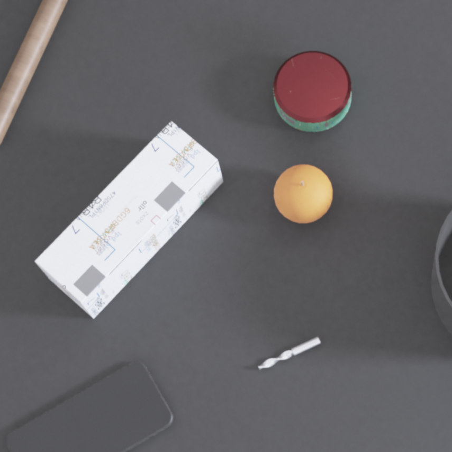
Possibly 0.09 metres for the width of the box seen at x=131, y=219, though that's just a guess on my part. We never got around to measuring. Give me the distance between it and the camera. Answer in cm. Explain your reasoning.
Physical size: about 8.8 cm
Edge pixels: (103, 190), (161, 246)
Apparent size = sqrt((161 - 103)^2 + (246 - 190)^2) = 81 px
Focal length: about 1270 px
Distance from the camera = focal length * physical size / apparent size = 1270 * 8.8 / 81 = 138.0 cm
